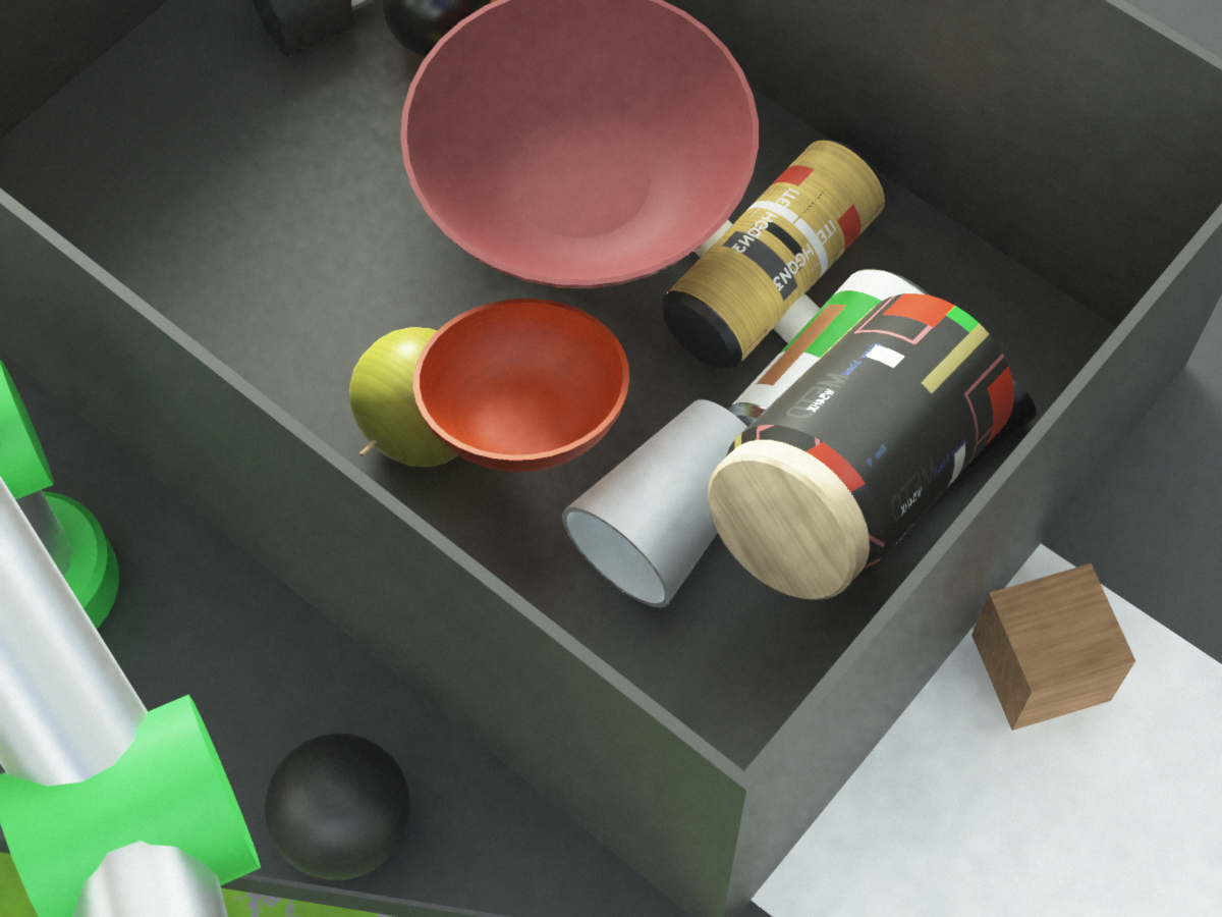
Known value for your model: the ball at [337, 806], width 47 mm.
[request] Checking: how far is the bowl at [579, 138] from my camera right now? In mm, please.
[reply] Approx. 743 mm
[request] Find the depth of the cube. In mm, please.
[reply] Approx. 680 mm
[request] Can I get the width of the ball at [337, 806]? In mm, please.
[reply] 47 mm
